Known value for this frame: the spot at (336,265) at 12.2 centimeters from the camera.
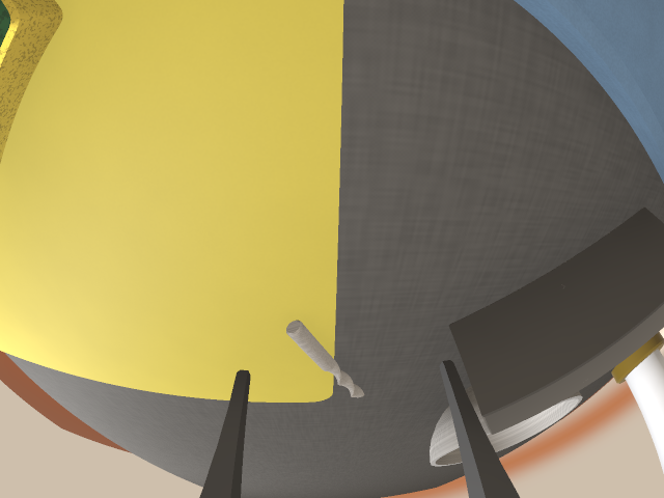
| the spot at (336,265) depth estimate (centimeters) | 12.2 |
